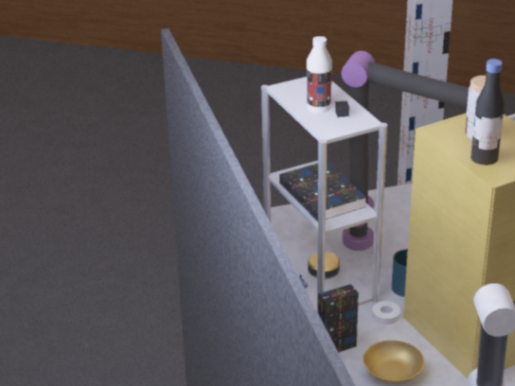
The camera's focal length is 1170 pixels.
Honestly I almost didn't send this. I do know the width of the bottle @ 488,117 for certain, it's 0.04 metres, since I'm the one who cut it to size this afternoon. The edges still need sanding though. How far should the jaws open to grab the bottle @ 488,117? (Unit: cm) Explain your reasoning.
True size ≈ 4.0 cm, as given
No estimate is needed, so the answer is 4.0 cm.
